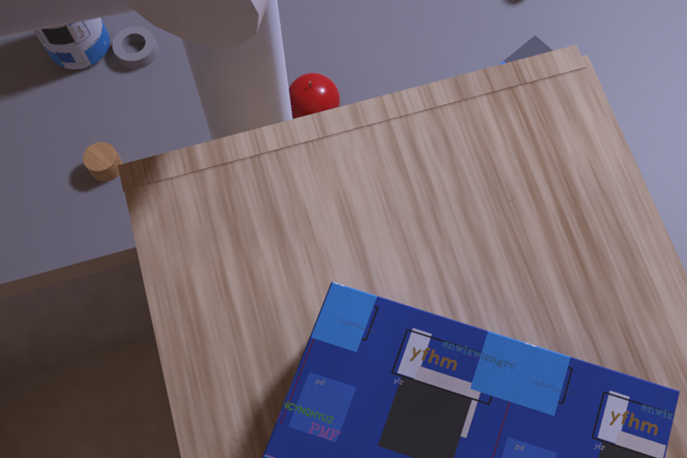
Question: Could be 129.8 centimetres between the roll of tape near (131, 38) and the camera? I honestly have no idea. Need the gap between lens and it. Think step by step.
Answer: True span ≈ 5.5 cm
Endpoints: (116, 56), (154, 38)
Span in the image = √((154 − 116)² + (56 − 38)²) = 42 px
Focal length ≈ 930 px
Distance from the camera = focal length × true span / span in the image = 930 × 5.5 / 42 = 121.8 cm
